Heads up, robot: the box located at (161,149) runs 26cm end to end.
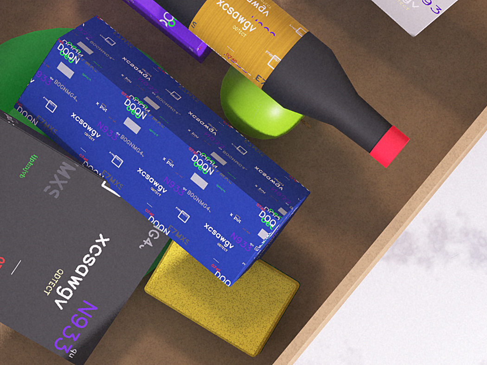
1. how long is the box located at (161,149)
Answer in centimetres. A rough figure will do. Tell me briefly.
It's 26cm long.
